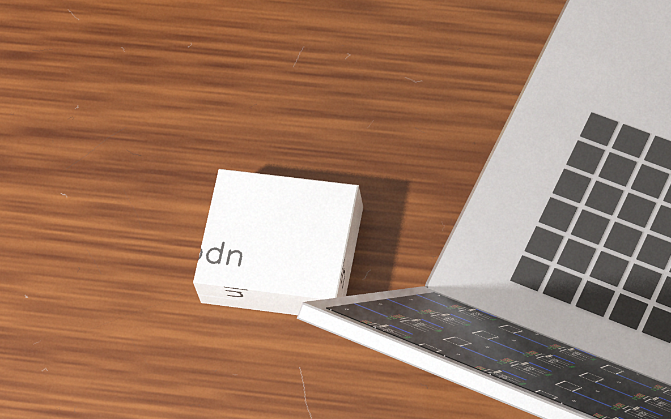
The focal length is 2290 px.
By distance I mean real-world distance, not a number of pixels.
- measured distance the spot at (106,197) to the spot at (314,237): 0.4 ft
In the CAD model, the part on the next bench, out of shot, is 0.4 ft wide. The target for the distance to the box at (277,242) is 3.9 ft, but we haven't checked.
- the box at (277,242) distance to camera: 4.1 ft
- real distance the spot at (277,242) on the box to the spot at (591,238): 0.6 ft
